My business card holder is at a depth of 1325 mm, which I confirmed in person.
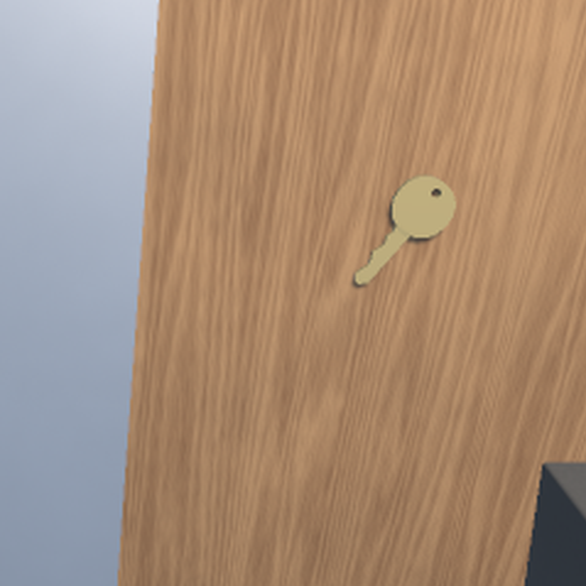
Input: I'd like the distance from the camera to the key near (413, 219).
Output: around 342 mm
